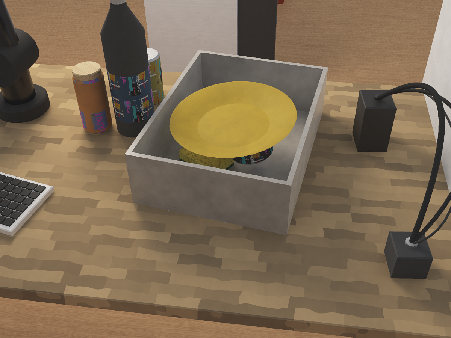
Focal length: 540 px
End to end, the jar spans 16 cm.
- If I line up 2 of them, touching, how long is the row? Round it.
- 32 cm
